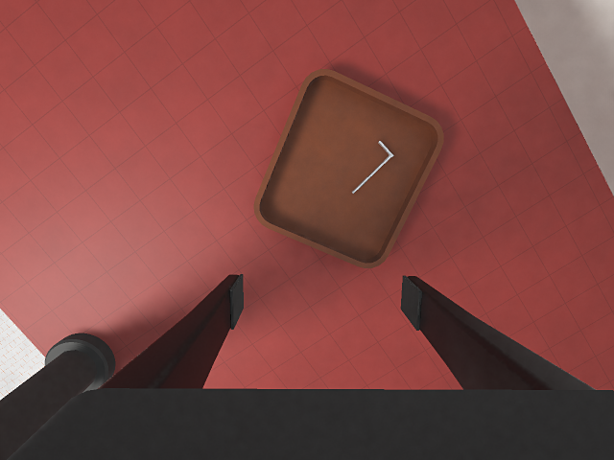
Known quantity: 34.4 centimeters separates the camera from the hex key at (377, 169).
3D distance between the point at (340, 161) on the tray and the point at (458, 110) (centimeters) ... 13.5
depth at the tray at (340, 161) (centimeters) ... 34.5
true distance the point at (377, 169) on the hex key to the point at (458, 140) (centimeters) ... 9.2
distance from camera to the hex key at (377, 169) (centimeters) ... 34.4
